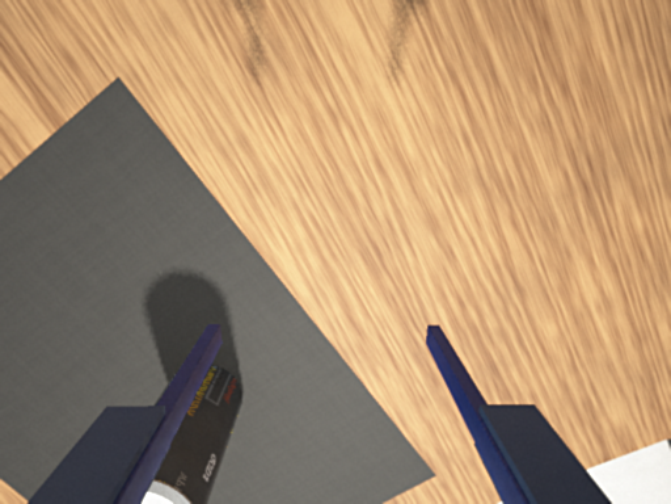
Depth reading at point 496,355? 12.9 inches.
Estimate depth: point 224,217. 11.4 inches.
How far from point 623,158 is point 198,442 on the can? 14.3 inches.
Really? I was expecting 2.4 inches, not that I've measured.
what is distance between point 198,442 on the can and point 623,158 14.3 inches.
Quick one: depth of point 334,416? 13.6 inches.
